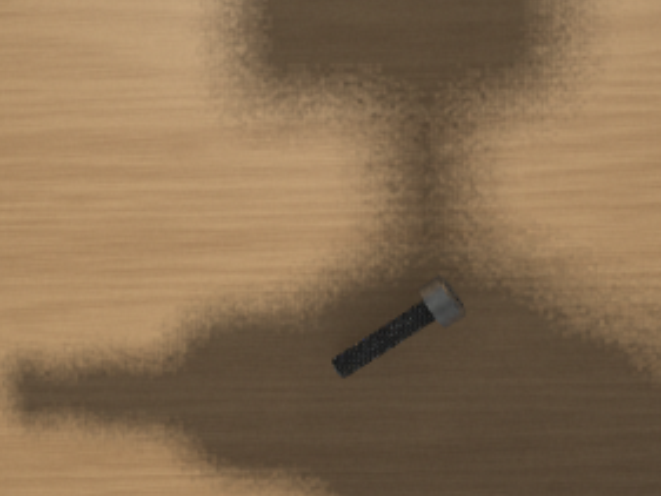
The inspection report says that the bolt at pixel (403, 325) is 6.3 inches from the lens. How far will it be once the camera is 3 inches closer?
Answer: 3.3 inches
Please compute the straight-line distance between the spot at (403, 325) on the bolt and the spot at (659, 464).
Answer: ~2.6 inches
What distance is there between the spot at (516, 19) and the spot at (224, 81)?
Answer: ~2.1 inches
